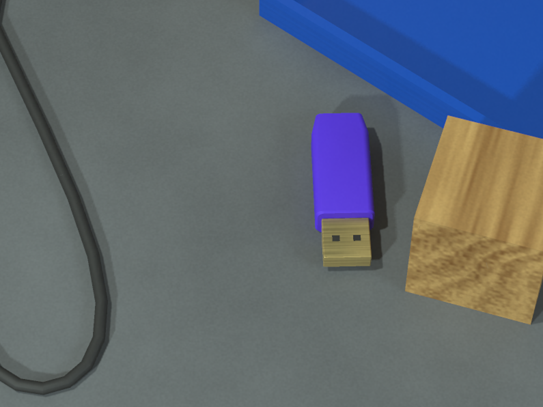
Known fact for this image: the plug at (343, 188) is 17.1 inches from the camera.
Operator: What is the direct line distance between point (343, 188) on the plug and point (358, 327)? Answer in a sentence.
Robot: Measured point to point, point (343, 188) on the plug and point (358, 327) are 1.5 inches apart.
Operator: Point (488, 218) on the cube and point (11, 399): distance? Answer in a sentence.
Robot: The vector from point (488, 218) on the cube to point (11, 399) has a length of 4.8 inches.
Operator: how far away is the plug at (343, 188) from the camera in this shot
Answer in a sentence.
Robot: Relative to the camera, the plug at (343, 188) sits at a depth of 17.1 inches.
